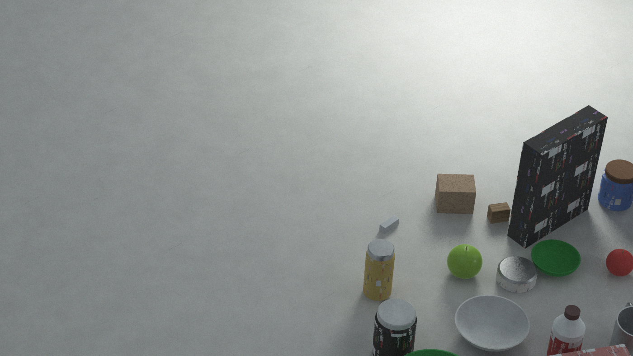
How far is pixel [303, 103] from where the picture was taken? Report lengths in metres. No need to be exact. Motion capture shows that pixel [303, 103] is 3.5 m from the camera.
3.5 m.

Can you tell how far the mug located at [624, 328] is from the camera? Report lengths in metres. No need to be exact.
2.9 m.

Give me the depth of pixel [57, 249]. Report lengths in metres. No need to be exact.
3.1 m.

